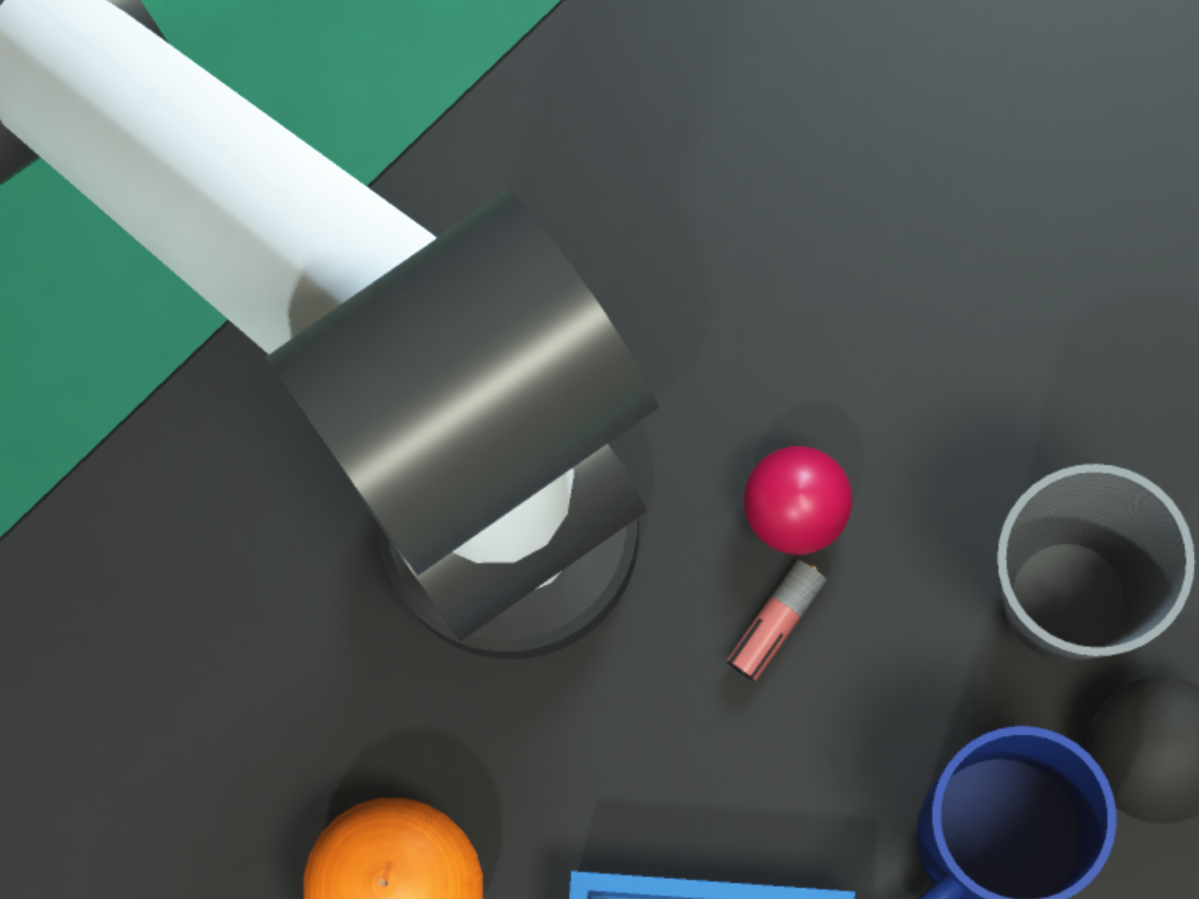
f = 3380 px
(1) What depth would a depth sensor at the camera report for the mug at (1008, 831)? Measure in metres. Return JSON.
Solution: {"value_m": 1.33}
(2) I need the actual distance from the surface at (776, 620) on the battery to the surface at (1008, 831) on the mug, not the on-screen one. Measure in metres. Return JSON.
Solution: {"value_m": 0.12}
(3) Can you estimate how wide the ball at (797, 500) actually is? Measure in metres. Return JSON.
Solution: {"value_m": 0.04}
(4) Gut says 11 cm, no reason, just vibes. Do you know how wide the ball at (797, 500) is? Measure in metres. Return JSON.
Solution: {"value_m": 0.04}
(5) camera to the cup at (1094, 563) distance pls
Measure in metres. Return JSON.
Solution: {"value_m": 1.34}
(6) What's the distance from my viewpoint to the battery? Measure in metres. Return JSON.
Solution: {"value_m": 1.34}
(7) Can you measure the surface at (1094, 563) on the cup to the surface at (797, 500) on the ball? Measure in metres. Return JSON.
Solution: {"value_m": 0.12}
